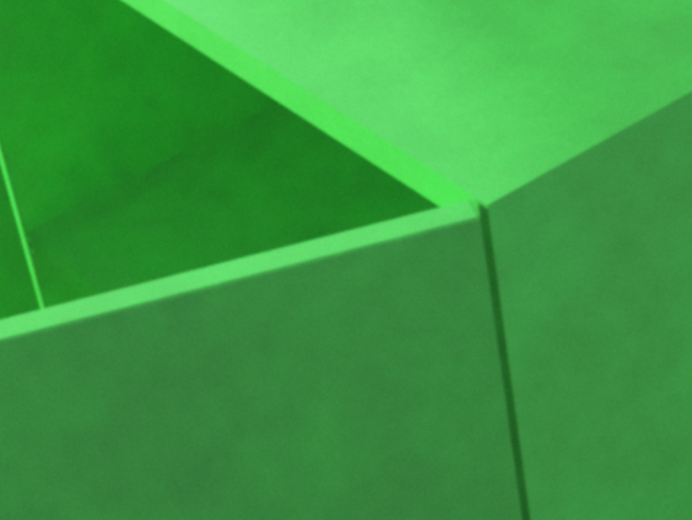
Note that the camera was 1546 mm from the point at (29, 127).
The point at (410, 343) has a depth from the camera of 1050 mm.
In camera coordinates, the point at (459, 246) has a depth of 1026 mm.
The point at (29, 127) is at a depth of 1546 mm.
